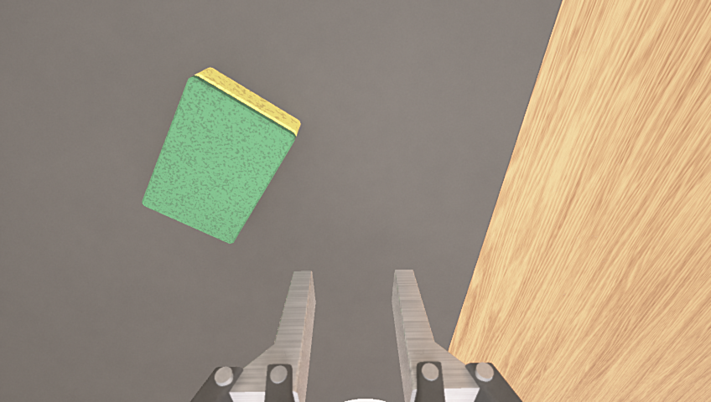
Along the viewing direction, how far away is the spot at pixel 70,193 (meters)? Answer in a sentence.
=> It's about 0.215 m away.
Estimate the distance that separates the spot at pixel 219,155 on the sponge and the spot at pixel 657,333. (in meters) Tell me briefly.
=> Roughly 2.508 m.
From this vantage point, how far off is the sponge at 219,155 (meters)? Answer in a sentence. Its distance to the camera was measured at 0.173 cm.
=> That 0.173 cm doesn't fit this picture. I'd estimate 0.173 m.
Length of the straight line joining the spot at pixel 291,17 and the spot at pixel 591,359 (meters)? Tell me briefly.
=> About 2.498 m.
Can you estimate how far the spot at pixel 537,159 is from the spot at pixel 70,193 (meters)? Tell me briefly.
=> ~1.344 m
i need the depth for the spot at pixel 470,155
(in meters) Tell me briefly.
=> Looks like 0.204 m.
